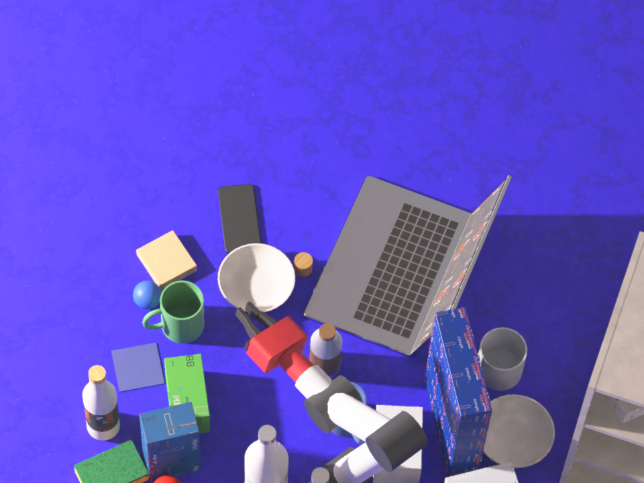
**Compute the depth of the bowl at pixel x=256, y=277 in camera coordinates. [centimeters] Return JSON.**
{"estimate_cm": 476}

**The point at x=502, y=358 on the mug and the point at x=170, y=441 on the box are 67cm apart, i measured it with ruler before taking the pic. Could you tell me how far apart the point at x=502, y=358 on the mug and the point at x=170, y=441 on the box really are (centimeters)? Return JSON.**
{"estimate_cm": 67}

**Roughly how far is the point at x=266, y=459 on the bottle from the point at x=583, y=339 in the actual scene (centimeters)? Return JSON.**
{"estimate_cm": 72}

